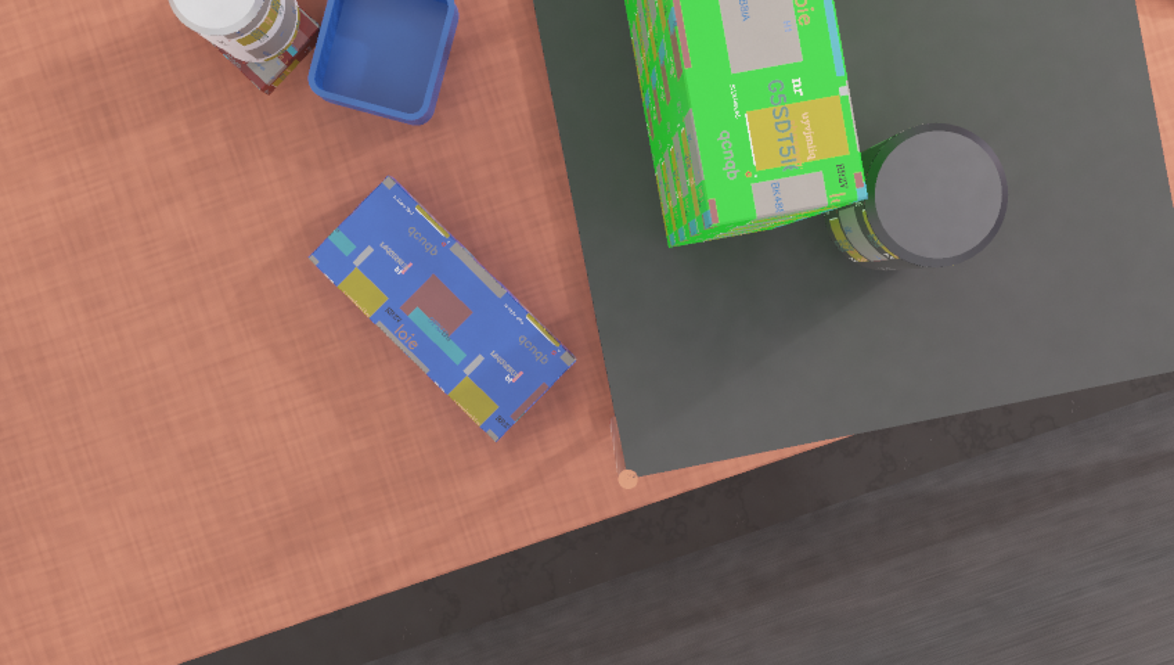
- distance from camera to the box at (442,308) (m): 1.07
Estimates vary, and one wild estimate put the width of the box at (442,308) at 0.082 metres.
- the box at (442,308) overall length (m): 0.195
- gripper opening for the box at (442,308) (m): 0.088
